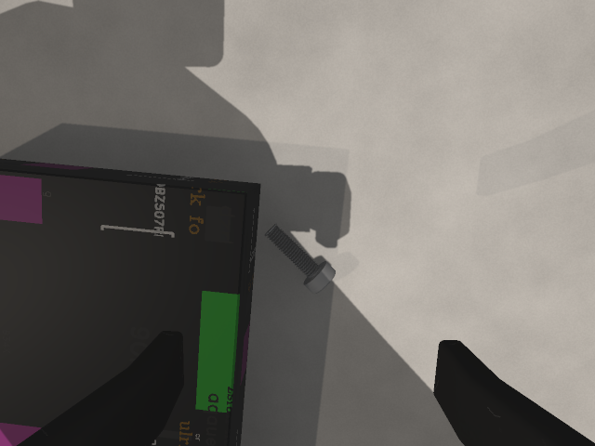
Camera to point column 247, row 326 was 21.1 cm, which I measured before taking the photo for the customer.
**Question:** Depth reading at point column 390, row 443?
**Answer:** 23 cm.

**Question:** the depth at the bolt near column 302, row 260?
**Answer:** 20.1 cm.

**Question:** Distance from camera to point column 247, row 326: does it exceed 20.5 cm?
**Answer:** Yep.

